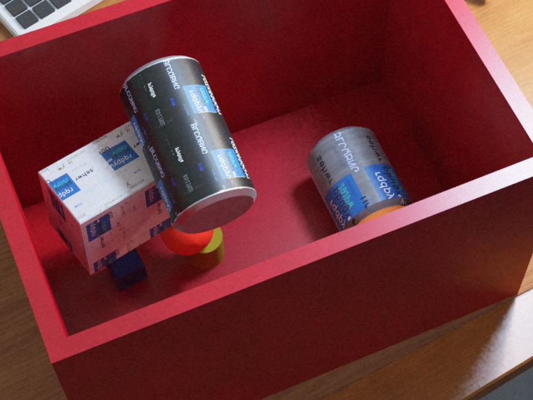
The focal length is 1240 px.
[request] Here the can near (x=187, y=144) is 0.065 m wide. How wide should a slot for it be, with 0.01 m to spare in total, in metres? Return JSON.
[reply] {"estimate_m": 0.075}
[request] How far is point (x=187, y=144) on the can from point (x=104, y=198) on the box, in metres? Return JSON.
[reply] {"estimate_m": 0.083}
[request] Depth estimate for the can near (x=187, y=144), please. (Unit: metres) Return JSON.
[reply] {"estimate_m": 0.908}
